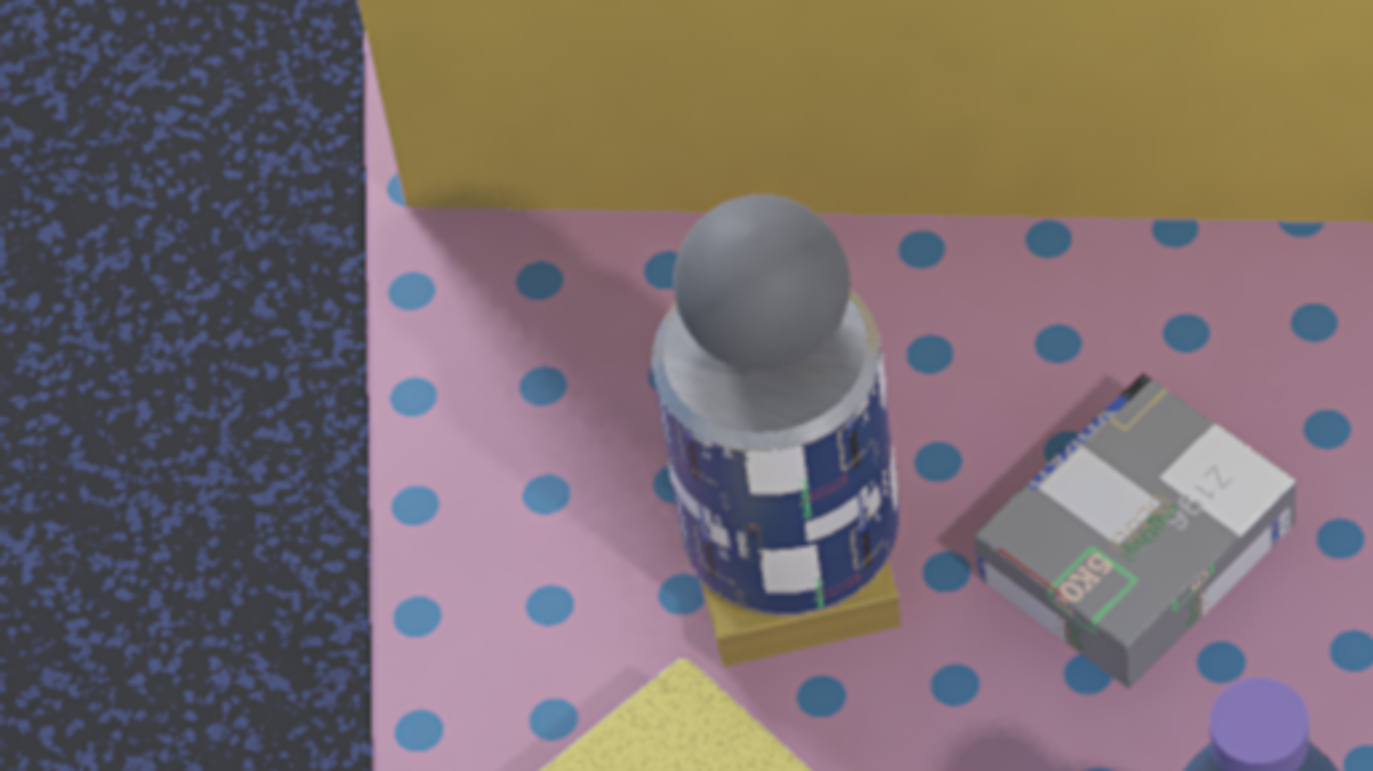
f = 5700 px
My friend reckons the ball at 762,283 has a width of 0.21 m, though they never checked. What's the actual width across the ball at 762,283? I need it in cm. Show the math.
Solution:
Distance ≈ 181.0 cm
Opposite edges: (674, 283), (850, 283)
Apparent size = 850 − 674 = 176 px
True size = distance × apparent size / focal length = 181.0 × 176 / 5700 = 5.6 cm
